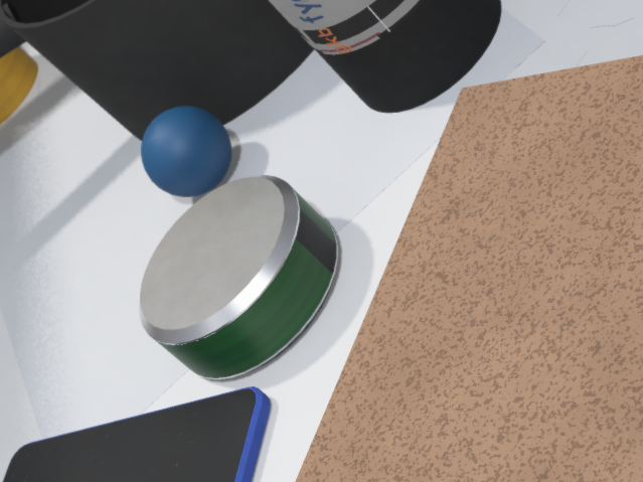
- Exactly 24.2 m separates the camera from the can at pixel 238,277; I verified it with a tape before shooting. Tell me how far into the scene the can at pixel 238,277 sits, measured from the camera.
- That 24.2 m doesn't fit this picture. I'd estimate 24.2 in.
